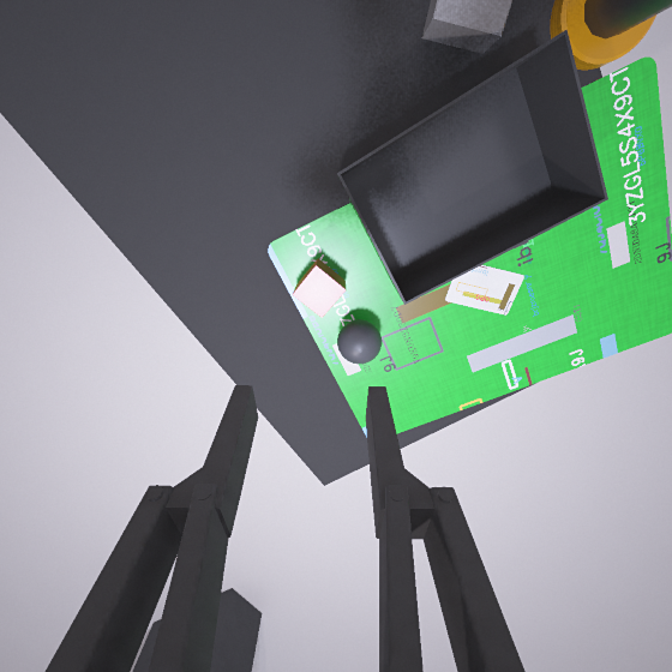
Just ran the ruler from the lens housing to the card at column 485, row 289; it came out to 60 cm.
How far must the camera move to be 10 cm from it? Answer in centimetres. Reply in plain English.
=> That would be 50 cm.
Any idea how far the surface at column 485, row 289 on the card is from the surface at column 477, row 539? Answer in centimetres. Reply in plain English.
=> The straight-line distance between the surface at column 485, row 289 on the card and the surface at column 477, row 539 is 233.7 cm.
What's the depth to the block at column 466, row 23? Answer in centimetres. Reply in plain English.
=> The range from the camera to the block at column 466, row 23 is 41.2 cm.
